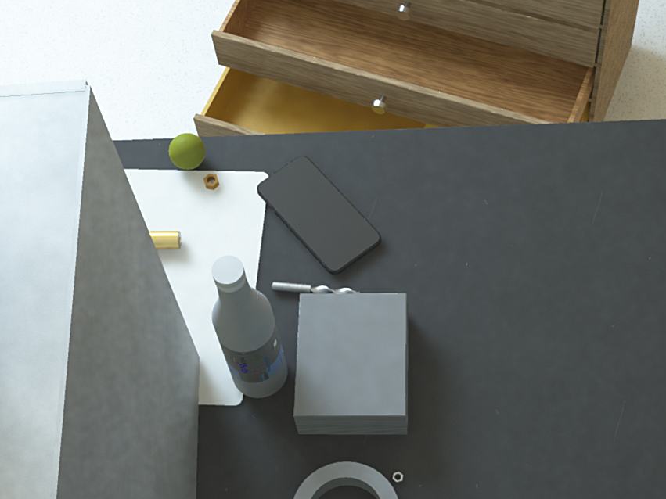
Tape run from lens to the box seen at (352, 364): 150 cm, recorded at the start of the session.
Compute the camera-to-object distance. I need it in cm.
150
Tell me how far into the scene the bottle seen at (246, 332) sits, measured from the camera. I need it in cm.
140.7
